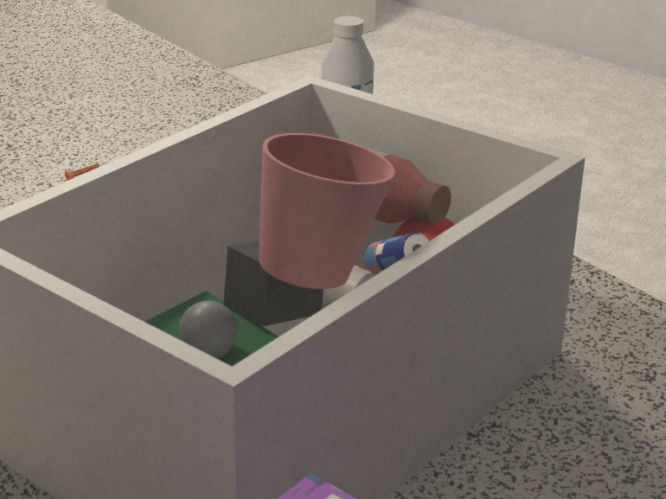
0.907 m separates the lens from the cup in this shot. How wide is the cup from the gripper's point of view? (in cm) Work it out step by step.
Distance ≈ 90.7 cm (from the question)
Endpoints: (262, 198), (371, 225)
Span in the image = √((371 - 262)² + (225 - 198)²) = 112 px
Focal length ≈ 1220 px
Physical span = distance × span in the image / focal length = 90.7 × 112 / 1220 = 8.3 cm
